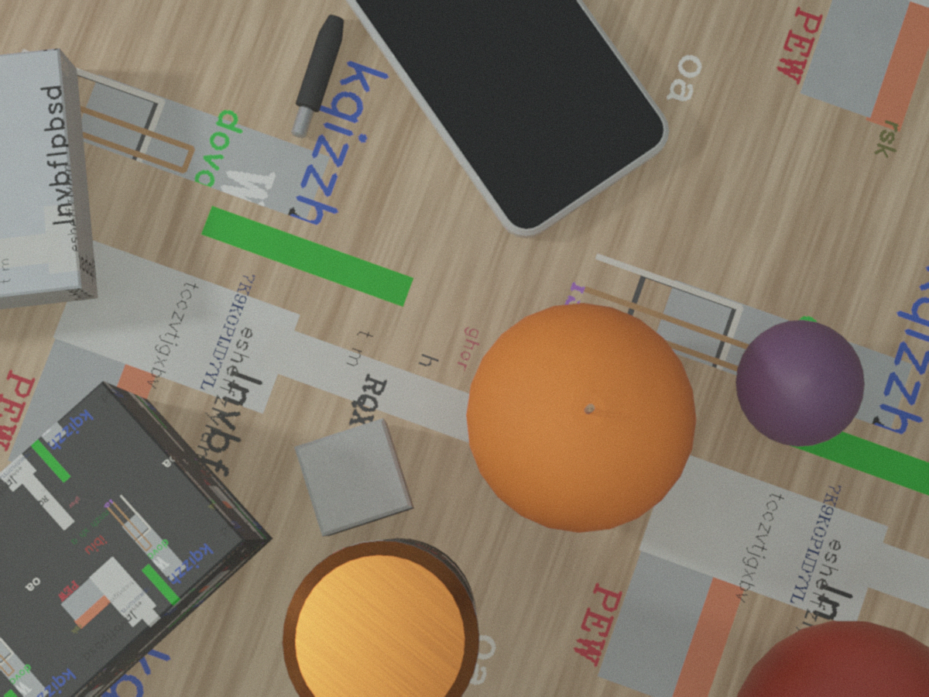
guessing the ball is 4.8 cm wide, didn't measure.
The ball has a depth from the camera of 54.5 cm.
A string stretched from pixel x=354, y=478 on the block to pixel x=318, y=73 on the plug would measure 14.5 cm.
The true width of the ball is 4.2 cm.
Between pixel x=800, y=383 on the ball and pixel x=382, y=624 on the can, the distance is 17.6 cm.
